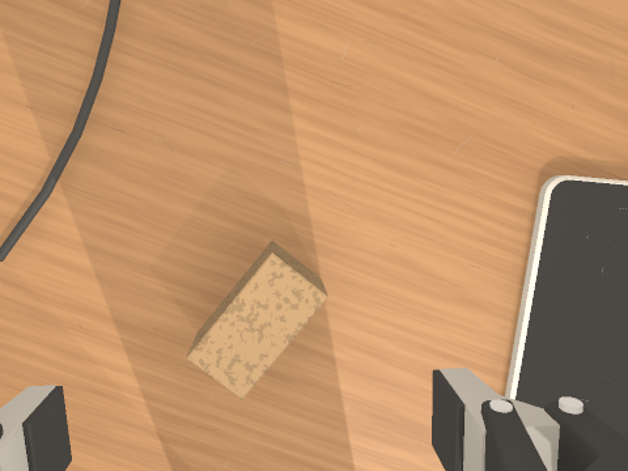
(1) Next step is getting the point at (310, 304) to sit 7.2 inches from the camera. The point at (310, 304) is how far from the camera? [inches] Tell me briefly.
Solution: 8.6 inches from the camera.
